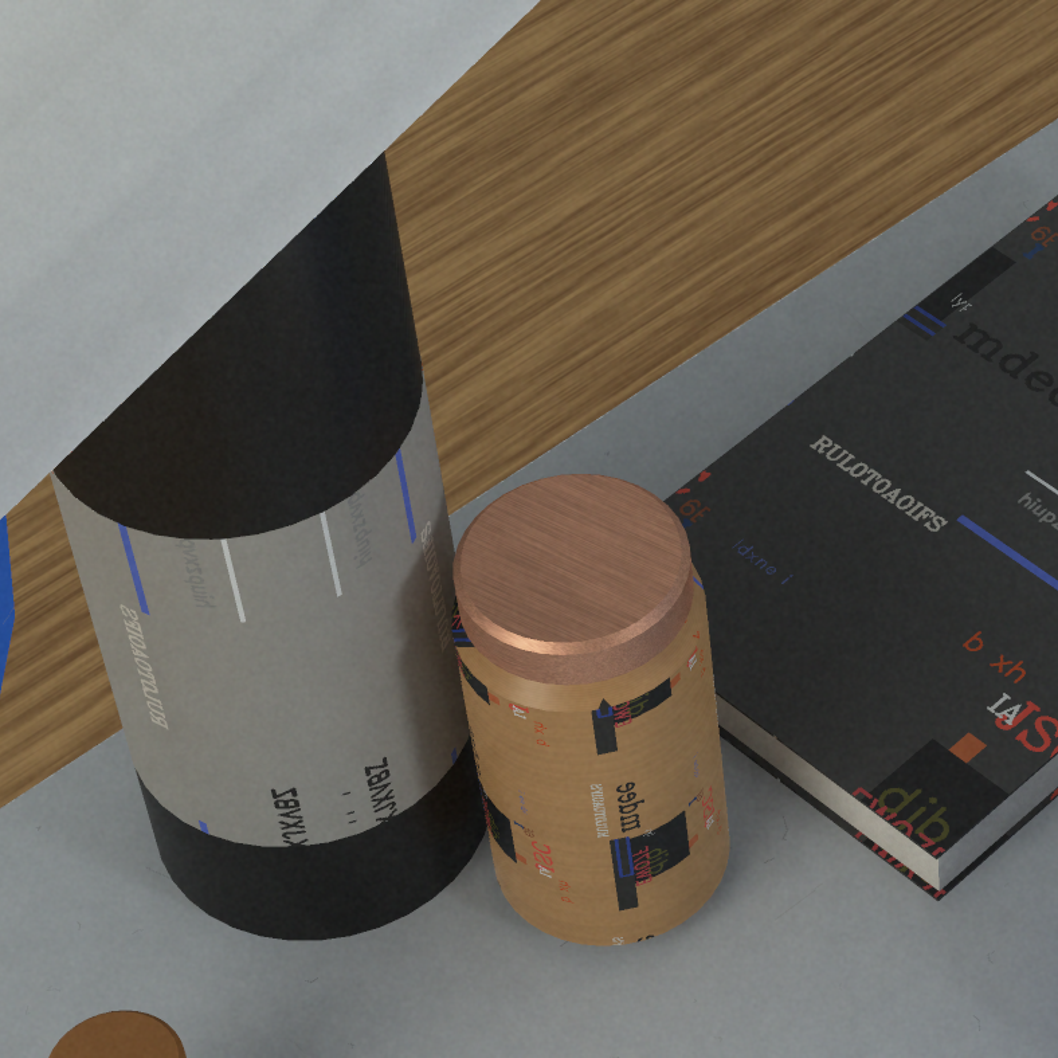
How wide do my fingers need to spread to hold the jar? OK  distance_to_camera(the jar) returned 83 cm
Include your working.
Depth = 83.0 cm, as given
Edges: (471, 731), (713, 688)
Size in pixels = √((713 − 471)² + (731 − 688)²) = 246 px
Focal length ≈ 3920 px
Physical size = depth × size in pixels ÷ focal length = 83.0 × 246 ÷ 3920 = 5.2 cm
